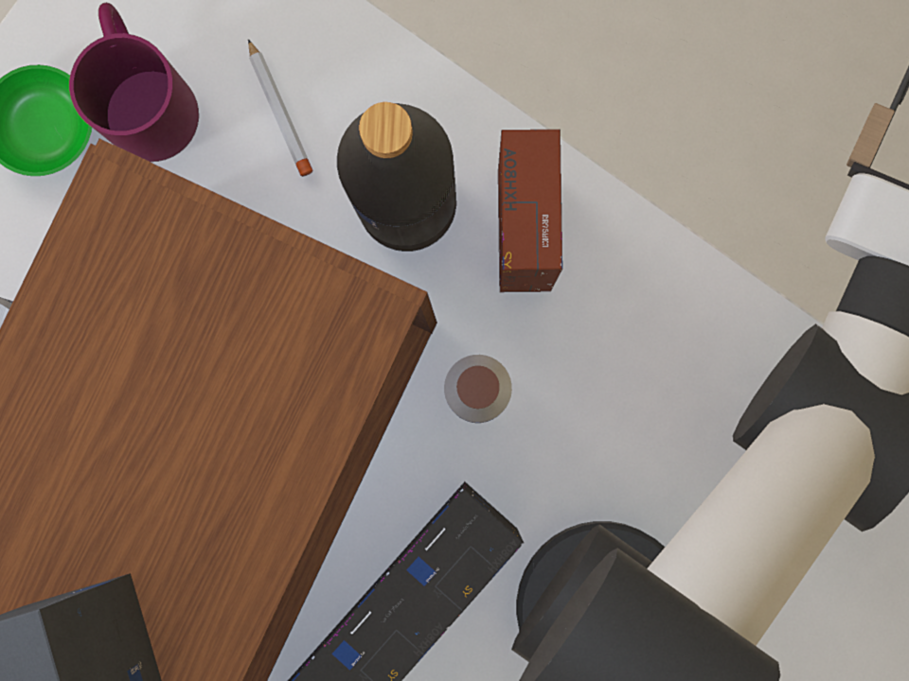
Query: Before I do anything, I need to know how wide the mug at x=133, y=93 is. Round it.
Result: ~7 cm
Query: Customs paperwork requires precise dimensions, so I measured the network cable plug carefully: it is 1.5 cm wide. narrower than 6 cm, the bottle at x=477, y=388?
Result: Yes
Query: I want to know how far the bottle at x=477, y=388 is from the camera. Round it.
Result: ~113 cm
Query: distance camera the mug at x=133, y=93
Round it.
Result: ~124 cm
